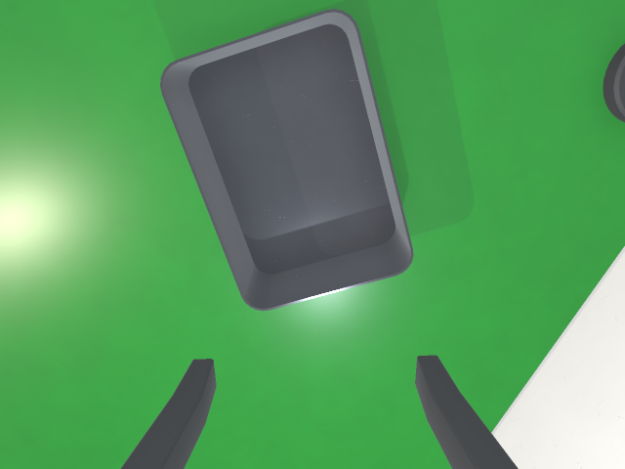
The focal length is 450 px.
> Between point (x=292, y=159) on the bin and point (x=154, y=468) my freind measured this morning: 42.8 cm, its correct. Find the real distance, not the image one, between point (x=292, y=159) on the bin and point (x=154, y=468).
42.8 cm
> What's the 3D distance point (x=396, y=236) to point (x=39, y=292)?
roughly 45.8 cm
